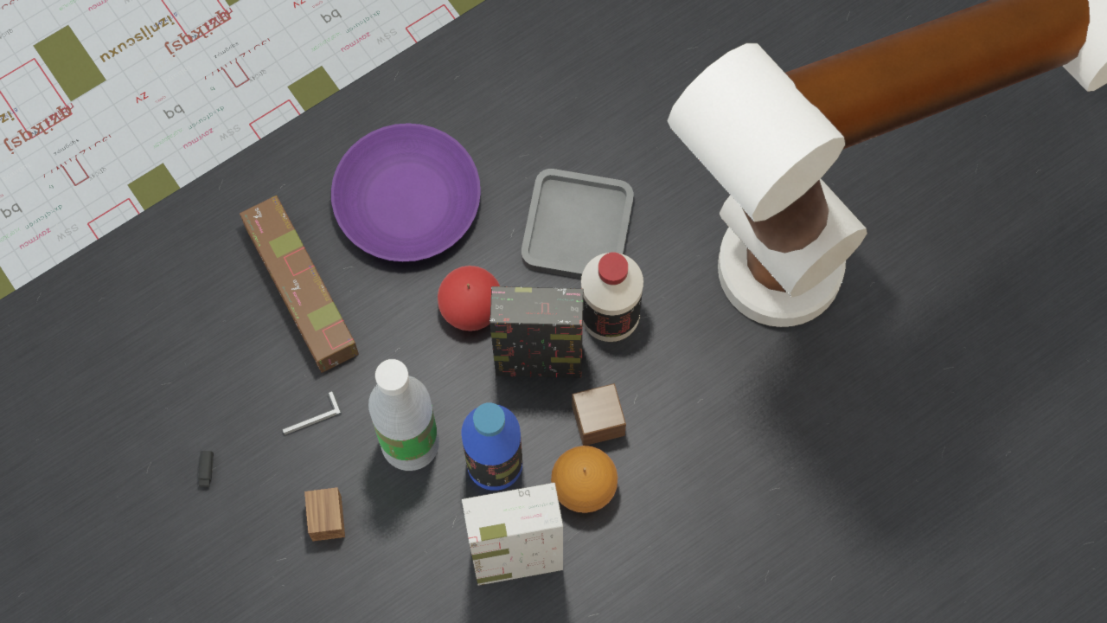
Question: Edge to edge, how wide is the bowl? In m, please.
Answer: About 0.16 m

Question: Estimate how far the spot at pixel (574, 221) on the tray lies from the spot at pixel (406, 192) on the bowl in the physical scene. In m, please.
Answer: About 0.18 m

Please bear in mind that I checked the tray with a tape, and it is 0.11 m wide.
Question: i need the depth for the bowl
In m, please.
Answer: About 2.18 m

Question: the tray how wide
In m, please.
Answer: 0.11 m

